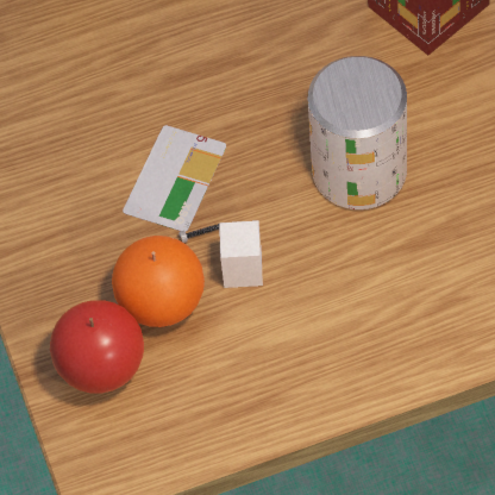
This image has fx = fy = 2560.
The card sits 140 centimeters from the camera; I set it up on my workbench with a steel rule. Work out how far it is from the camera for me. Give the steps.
Distance from the camera ~ 140.0 cm (your figure)
There's nothing to calculate: the depth is 140.0 cm.
